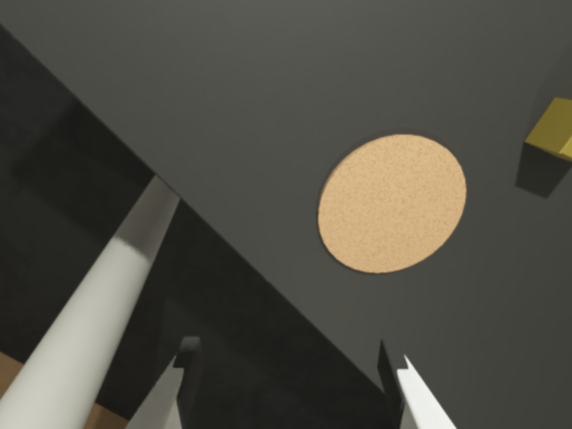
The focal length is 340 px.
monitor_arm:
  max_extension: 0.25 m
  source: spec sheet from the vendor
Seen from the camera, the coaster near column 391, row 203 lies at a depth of 0.23 m.
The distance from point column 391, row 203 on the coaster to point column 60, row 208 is 1.05 m.
